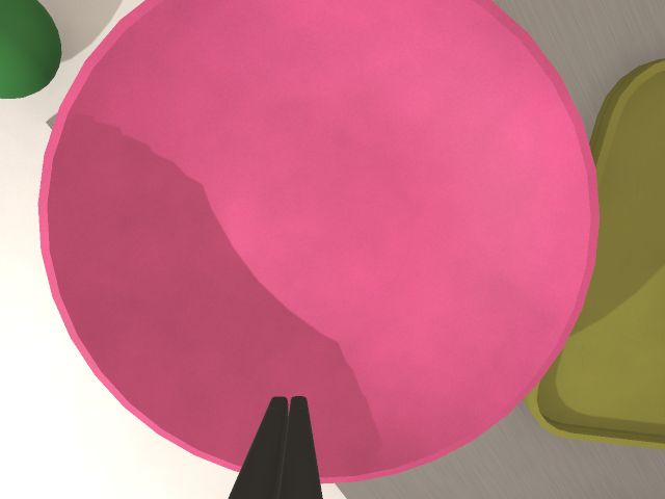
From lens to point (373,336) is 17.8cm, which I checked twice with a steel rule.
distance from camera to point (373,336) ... 17.8cm
